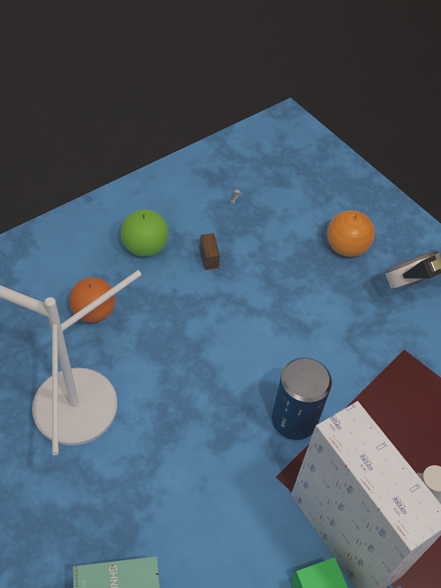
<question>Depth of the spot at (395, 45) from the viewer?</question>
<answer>Roughly 2.769 m.</answer>
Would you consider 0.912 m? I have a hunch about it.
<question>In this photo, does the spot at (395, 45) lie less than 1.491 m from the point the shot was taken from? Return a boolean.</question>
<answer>False</answer>
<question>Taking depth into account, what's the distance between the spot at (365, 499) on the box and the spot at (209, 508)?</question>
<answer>Roughly 0.261 m.</answer>
